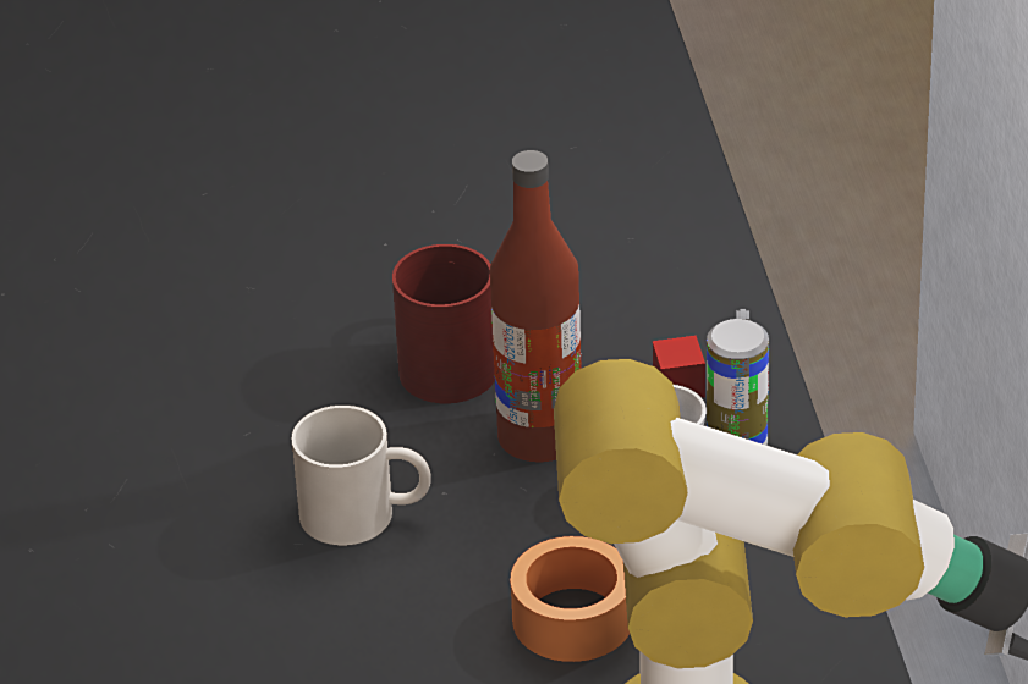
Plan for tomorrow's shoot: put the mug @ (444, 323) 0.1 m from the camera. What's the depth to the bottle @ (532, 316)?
3.21 m
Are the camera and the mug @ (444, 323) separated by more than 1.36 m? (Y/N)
Y
